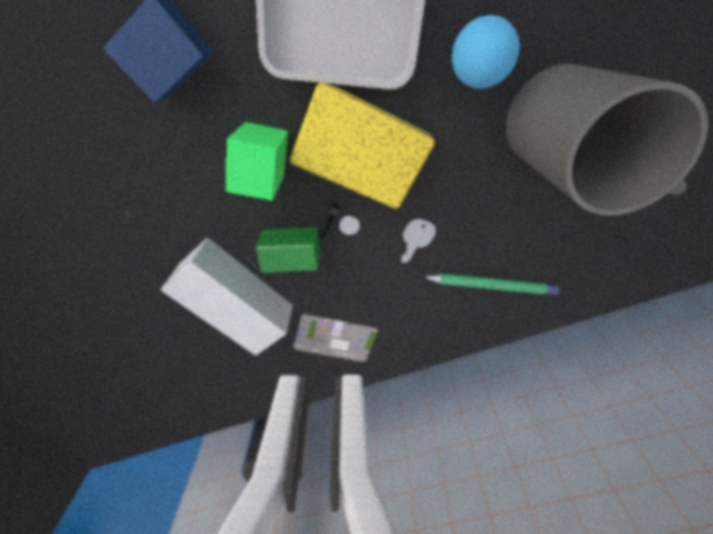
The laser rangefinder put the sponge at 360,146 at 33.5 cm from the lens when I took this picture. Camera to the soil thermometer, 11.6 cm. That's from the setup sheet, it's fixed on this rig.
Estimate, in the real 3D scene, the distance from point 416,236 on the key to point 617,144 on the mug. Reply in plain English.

Straight-line distance, point 416,236 on the key to point 617,144 on the mug: 19.8 cm.

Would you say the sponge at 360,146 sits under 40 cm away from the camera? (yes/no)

yes

